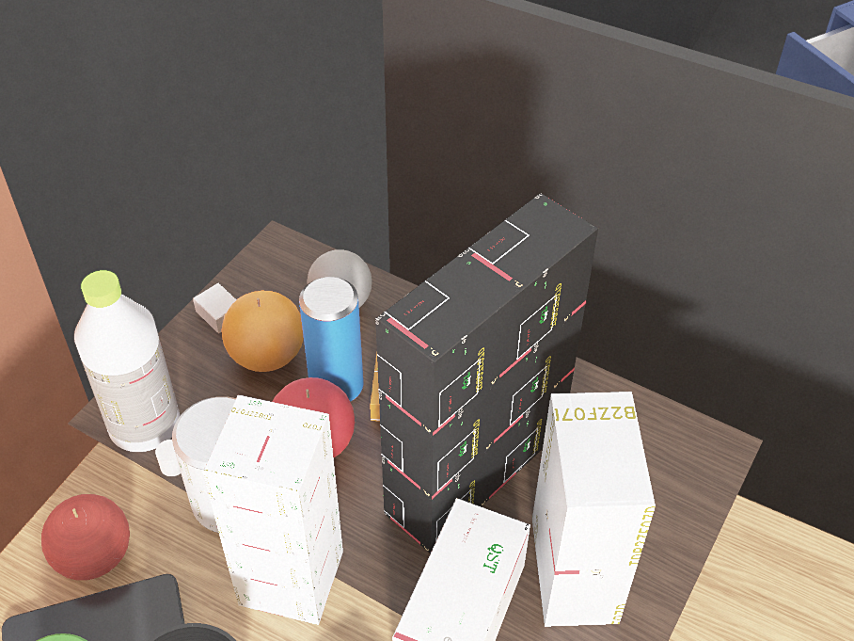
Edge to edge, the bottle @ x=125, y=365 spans 2.6 in.
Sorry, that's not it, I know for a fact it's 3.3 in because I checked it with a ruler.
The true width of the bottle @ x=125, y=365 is 3.3 in.
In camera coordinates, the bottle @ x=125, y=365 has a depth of 45.9 in.
